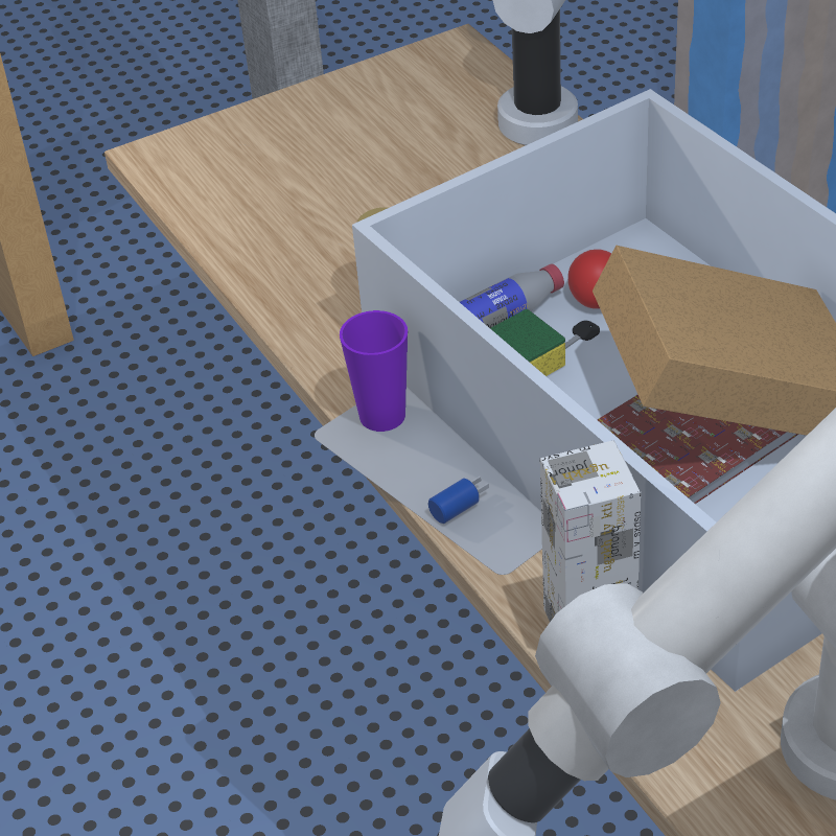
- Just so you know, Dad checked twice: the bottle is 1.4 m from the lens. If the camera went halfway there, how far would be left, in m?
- 0.7 m
